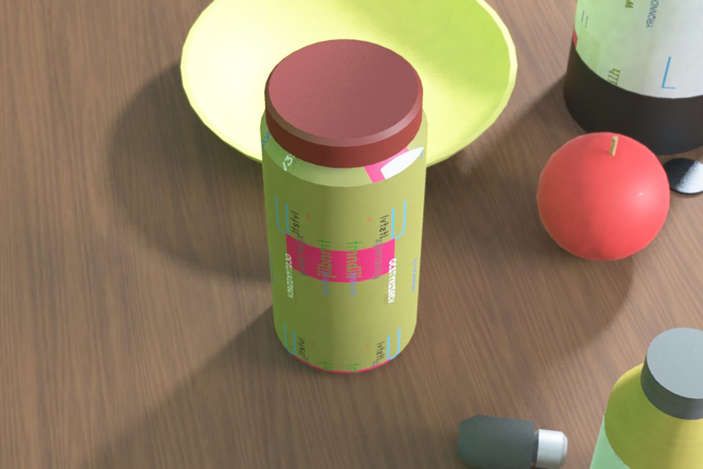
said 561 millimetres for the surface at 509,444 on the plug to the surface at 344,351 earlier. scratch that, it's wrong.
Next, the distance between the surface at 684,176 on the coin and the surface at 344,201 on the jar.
240 millimetres
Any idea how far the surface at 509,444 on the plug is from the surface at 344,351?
81 millimetres
